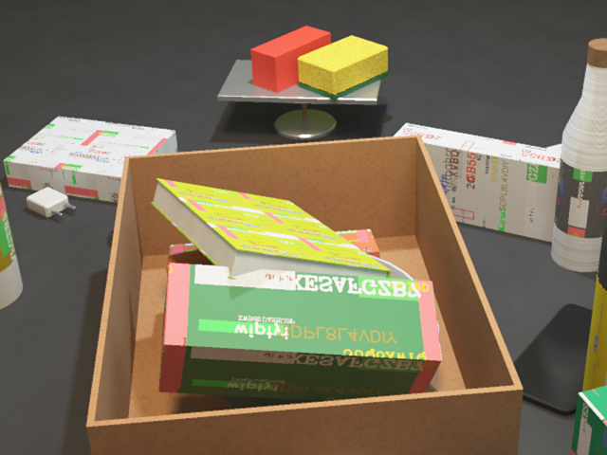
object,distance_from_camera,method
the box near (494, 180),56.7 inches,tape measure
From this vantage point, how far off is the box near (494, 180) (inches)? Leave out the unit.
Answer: 56.7
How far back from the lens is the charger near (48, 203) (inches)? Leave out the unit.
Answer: 61.2
